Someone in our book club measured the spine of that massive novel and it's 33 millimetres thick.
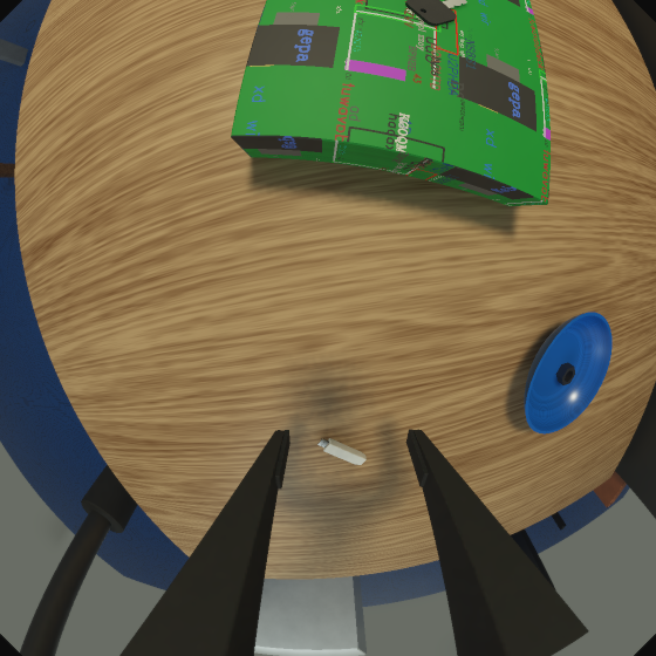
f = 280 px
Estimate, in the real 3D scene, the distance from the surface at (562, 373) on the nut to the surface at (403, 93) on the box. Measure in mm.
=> 269 millimetres.
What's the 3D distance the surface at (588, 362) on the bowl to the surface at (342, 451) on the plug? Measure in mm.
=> 268 millimetres.
